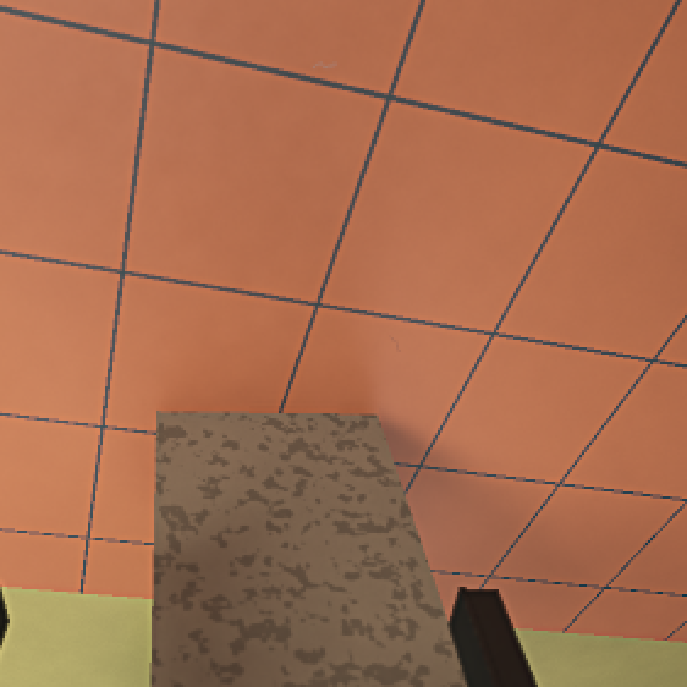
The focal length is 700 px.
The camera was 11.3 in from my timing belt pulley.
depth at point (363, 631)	5.3 in.
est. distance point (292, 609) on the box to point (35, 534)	4.2 in.
